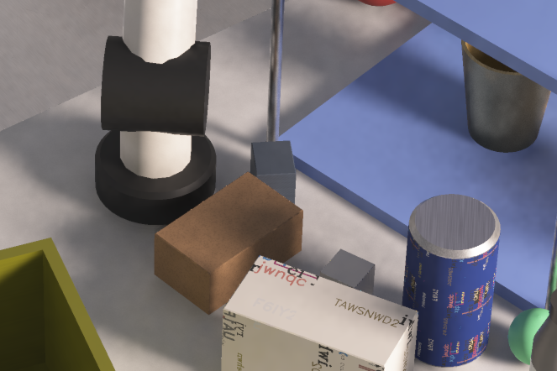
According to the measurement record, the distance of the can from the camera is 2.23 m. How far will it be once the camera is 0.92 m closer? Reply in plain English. It works out to 1.31 m.
